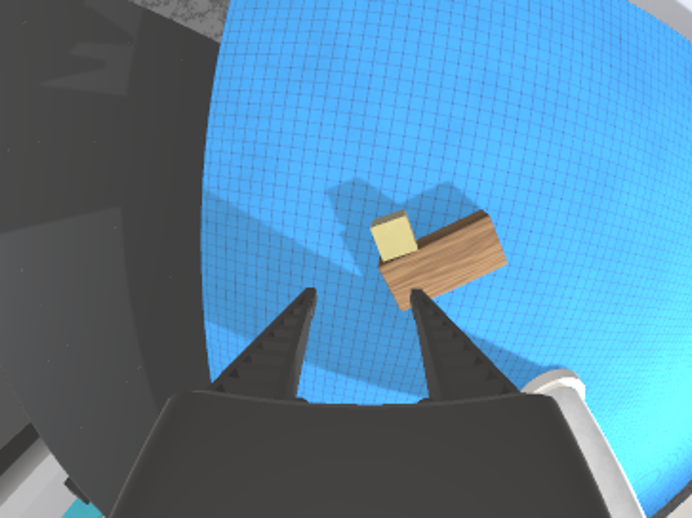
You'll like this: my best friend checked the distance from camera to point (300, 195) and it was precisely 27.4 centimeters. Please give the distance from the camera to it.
The camera is 27.4 centimeters from point (300, 195).
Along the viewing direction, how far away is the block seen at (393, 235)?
Depth: 24.4 centimeters.
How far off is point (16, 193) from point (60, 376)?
Straight line: 32.8 centimeters.
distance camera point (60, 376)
39.4 centimeters.
